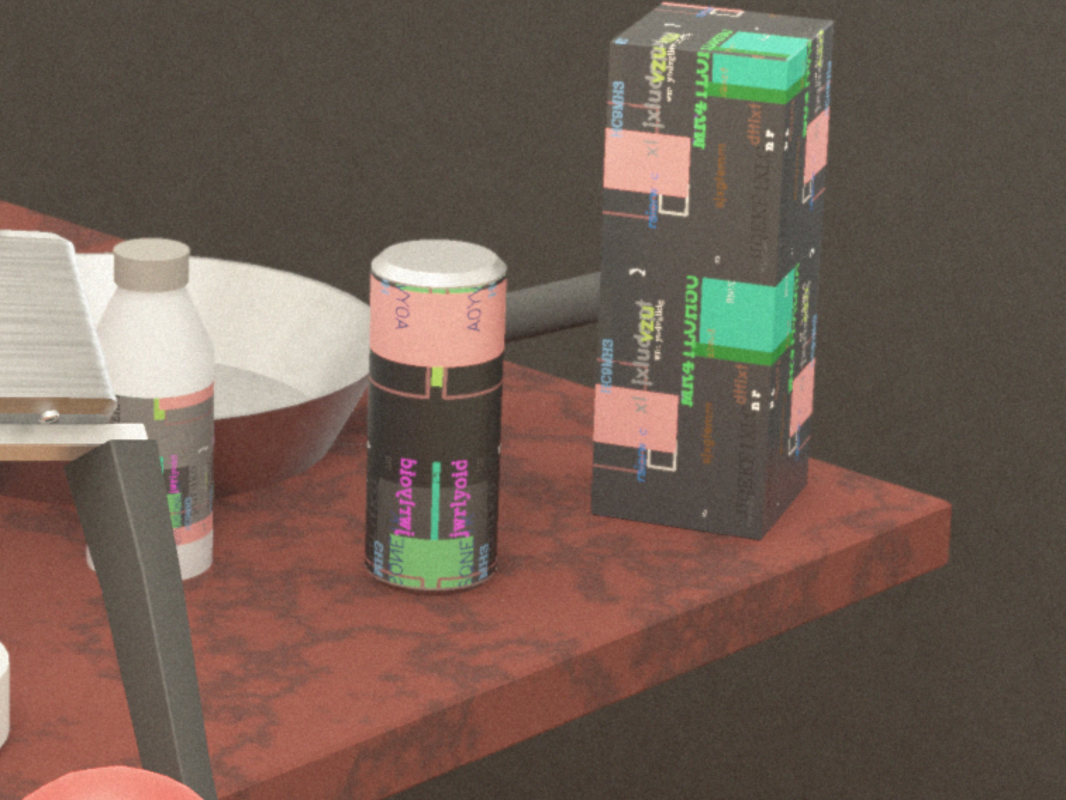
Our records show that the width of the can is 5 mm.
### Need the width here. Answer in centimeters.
About 5 centimetres, going by the photo. Is 5 mm a typo?

